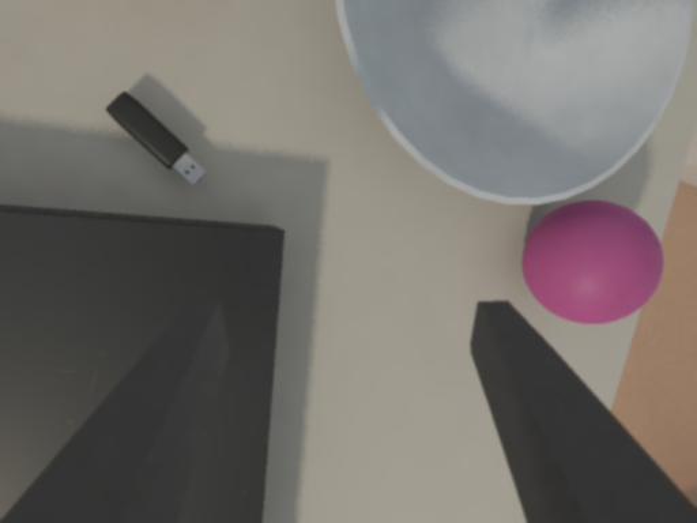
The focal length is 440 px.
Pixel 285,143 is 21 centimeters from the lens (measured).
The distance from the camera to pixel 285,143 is 21 centimeters.
